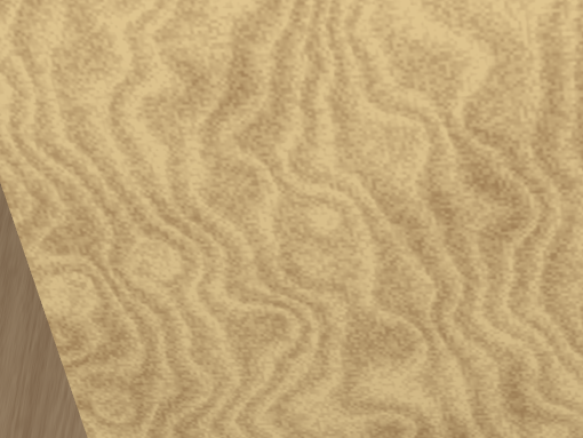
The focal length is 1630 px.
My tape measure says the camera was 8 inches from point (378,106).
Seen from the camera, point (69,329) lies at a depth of 9.3 inches.
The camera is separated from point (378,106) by 8 inches.
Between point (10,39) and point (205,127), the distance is 1 inch.
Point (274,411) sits 9.4 inches from the camera.
